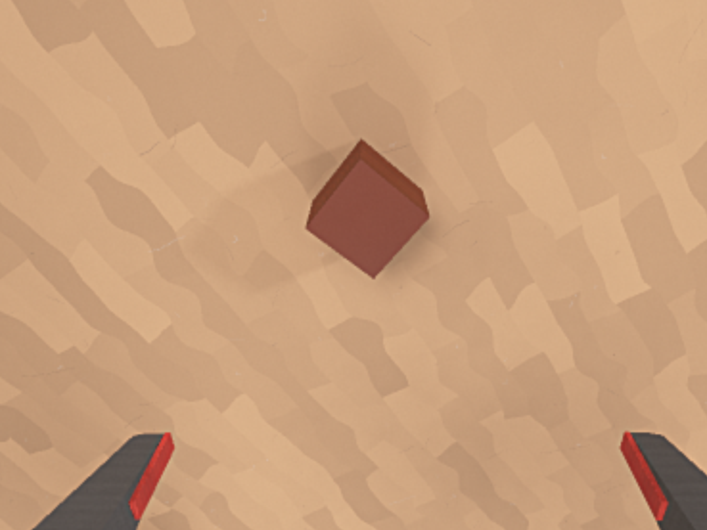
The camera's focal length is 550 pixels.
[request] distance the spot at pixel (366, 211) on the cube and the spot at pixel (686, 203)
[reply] 186 millimetres.
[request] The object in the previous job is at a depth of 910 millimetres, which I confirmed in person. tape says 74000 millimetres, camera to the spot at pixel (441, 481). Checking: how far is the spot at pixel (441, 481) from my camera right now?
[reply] It looks closer to 402 millimetres, so I'd double-check that 74000 millimetres.
